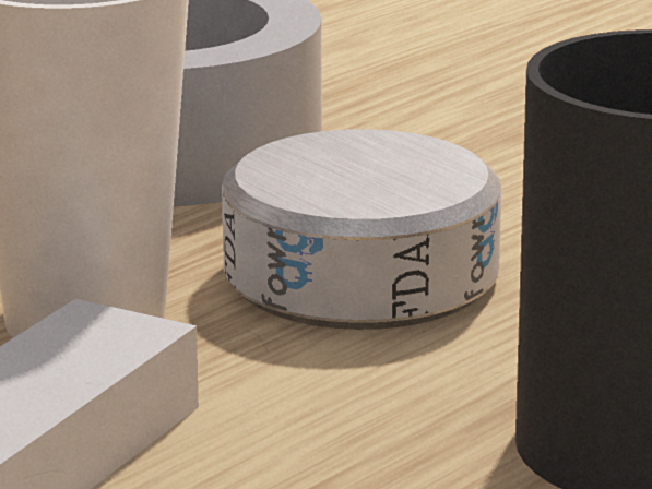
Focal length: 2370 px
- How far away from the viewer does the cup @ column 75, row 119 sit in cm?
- 64.8 cm.
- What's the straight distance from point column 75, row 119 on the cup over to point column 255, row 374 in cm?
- 8.8 cm.
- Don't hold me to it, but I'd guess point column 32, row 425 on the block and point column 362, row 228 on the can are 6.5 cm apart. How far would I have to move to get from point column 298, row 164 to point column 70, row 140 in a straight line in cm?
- 9.7 cm.
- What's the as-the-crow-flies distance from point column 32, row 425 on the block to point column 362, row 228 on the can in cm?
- 13.6 cm.
